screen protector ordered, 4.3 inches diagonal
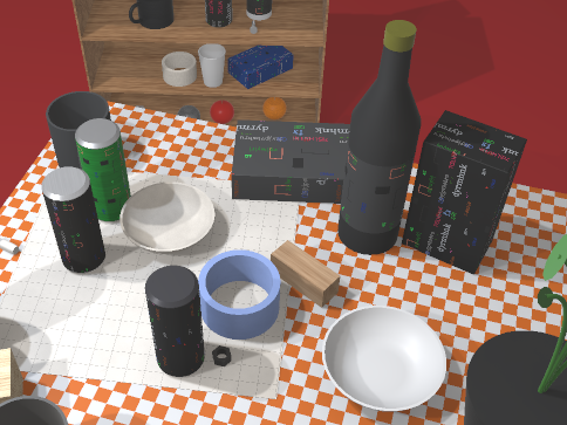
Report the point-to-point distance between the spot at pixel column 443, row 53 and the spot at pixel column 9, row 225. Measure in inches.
72.4 inches
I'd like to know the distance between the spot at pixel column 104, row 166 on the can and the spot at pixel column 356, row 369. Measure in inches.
14.7 inches
